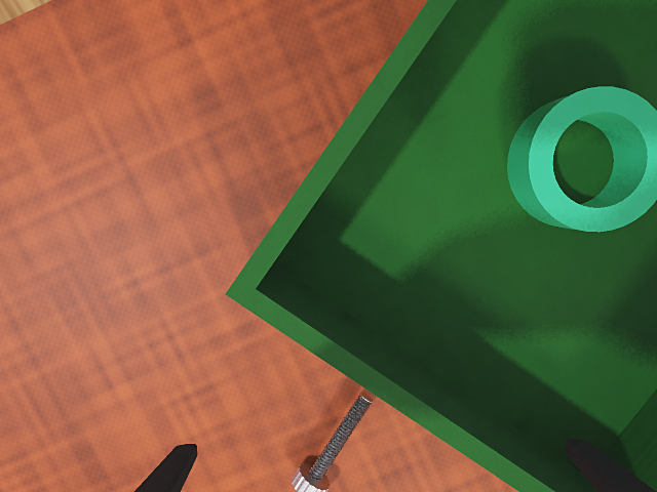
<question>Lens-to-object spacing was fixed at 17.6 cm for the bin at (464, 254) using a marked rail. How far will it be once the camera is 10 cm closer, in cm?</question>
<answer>7.6</answer>
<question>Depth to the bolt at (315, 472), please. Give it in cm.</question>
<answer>17.9</answer>
